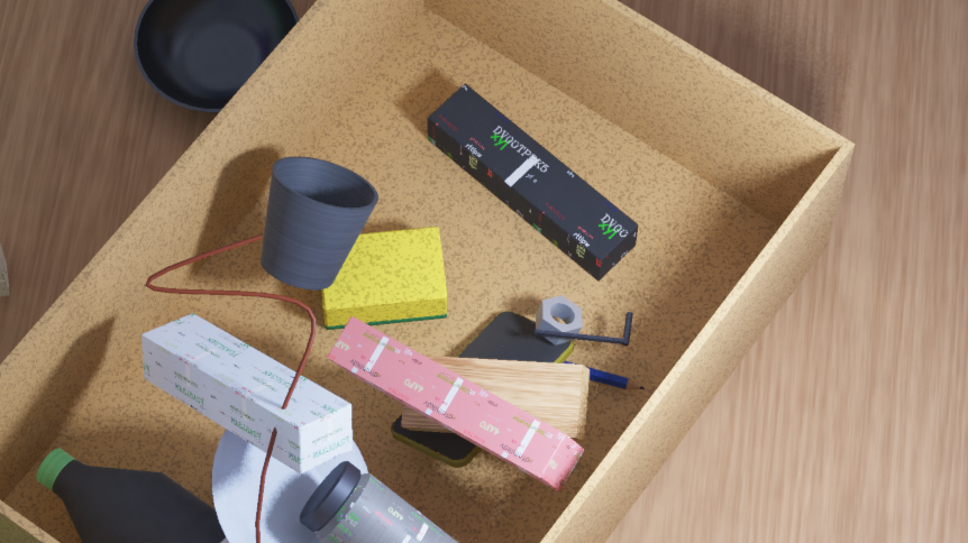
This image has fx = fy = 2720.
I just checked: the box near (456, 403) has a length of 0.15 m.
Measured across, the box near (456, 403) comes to 0.03 m.
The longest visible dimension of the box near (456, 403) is 0.15 m.
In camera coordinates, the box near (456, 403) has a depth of 1.47 m.
